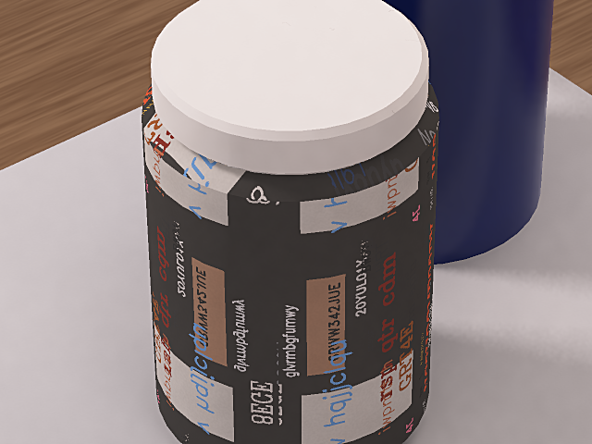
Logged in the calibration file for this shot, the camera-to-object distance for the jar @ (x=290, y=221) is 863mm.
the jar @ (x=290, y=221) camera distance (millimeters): 863
